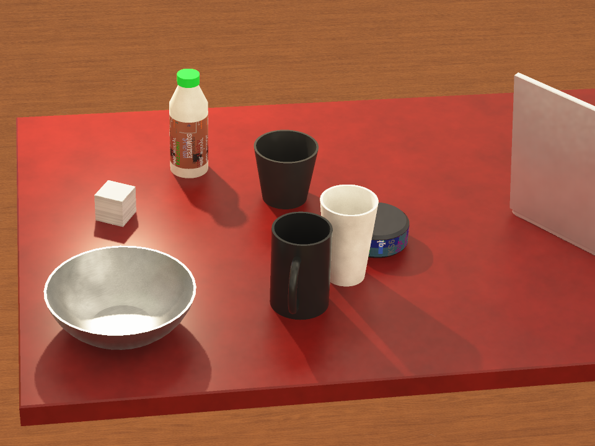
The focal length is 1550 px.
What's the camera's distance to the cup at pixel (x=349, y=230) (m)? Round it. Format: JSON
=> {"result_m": 1.9}
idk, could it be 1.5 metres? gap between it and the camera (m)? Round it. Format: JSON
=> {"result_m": 1.9}
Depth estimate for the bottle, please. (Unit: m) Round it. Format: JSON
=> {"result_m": 2.1}
